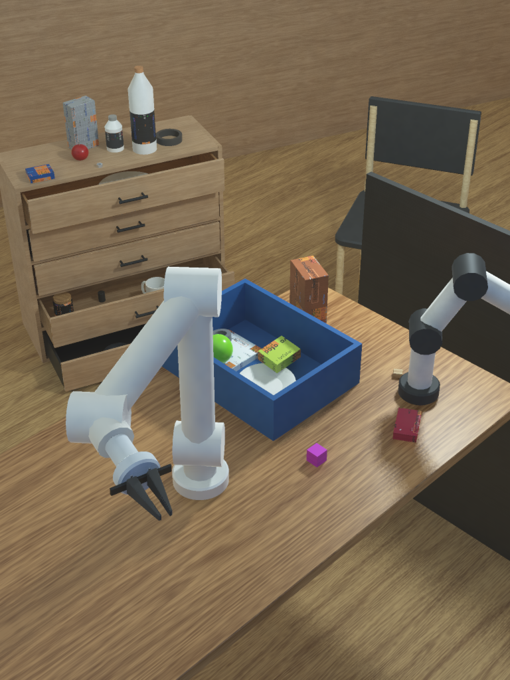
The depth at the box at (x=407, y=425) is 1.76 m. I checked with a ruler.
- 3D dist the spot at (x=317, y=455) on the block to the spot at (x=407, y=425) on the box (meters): 0.18
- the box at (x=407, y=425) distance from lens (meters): 1.76
